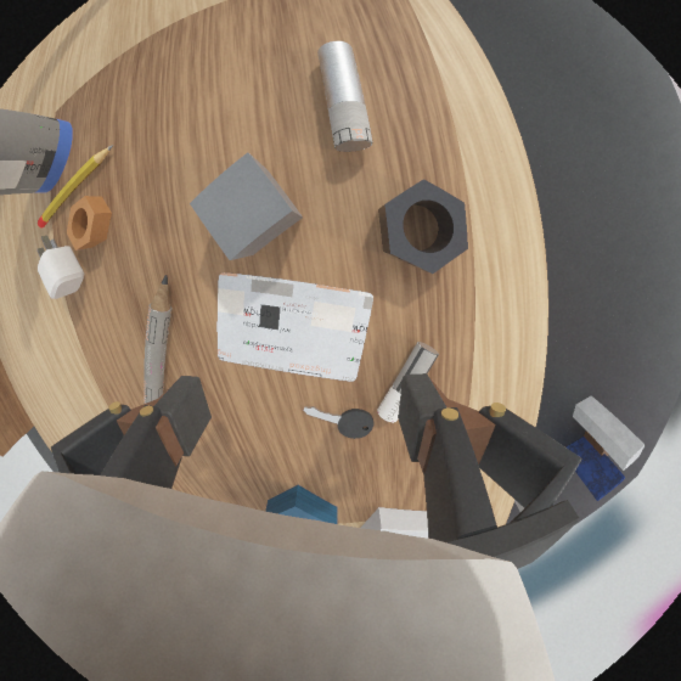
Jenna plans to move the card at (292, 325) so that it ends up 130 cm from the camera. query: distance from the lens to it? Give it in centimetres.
Approximately 14.3 cm.
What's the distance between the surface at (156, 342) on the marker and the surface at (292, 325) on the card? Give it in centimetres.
Just about 8.6 cm.
